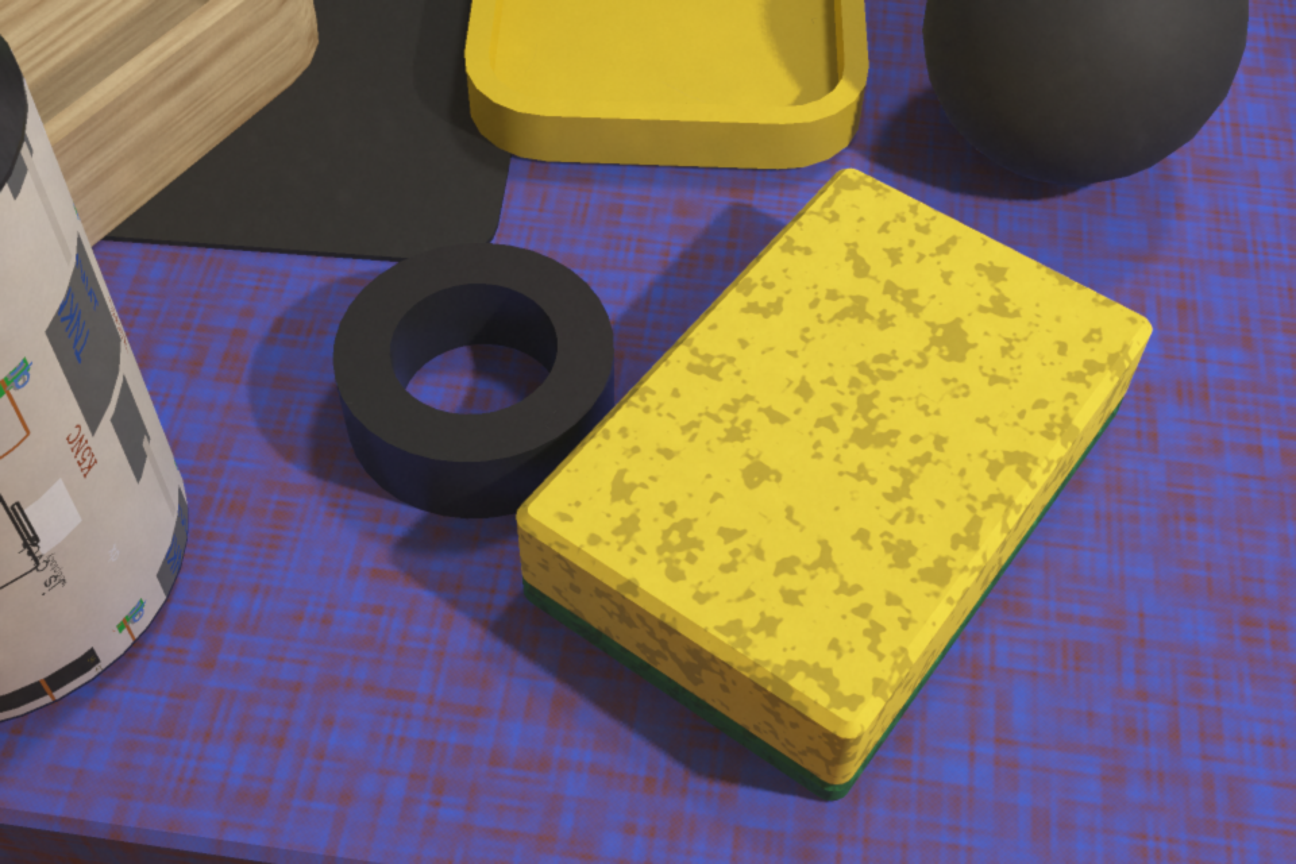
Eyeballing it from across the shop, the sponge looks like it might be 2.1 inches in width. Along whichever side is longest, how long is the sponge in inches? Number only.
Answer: 4.3
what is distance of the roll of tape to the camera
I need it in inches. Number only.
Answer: 12.7
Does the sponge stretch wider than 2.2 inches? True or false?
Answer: True
